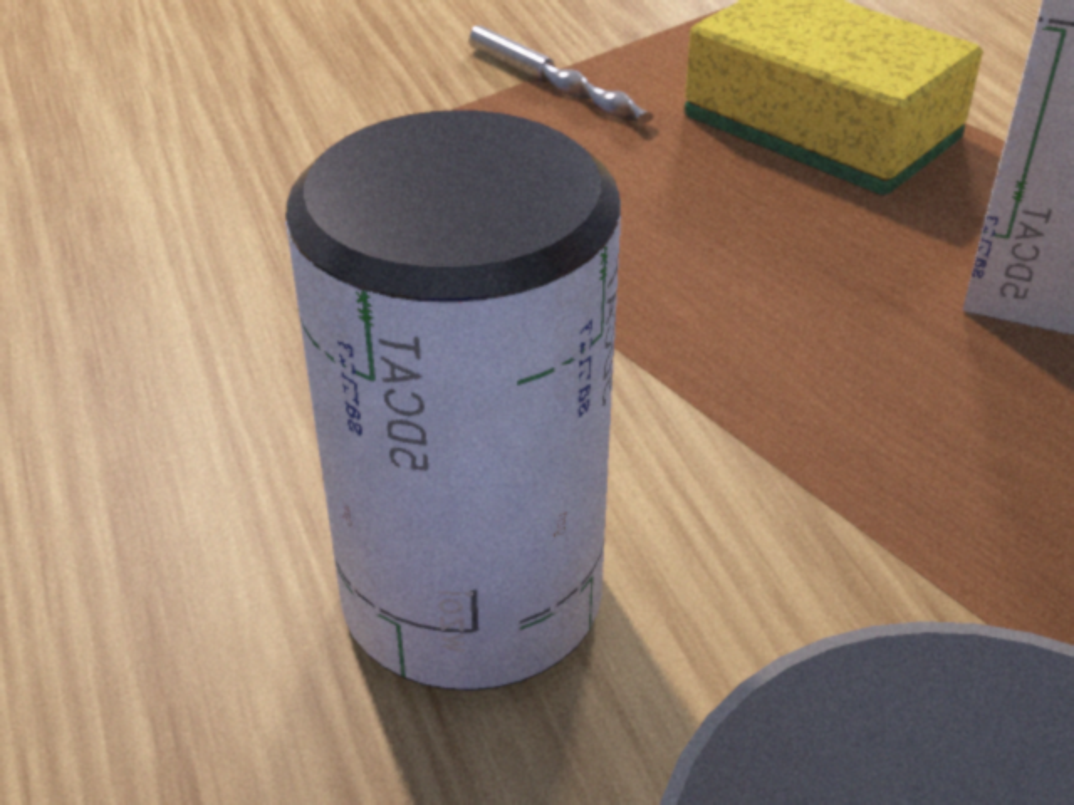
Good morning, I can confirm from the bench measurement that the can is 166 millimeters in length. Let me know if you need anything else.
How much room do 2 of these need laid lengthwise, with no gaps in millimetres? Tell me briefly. Going by the figure you gave, it's 332 millimeters.
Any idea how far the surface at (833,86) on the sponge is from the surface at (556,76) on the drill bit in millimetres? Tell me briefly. 150 millimeters
